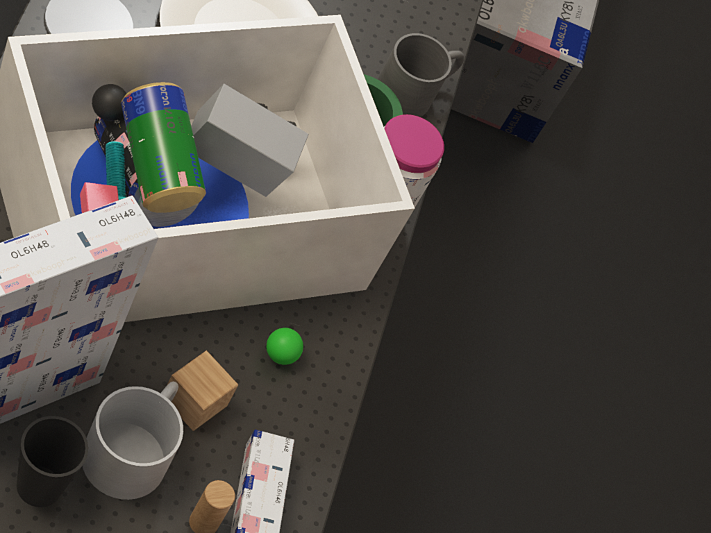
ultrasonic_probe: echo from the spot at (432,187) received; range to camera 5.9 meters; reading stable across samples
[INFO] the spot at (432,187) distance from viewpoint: 5.9 meters.
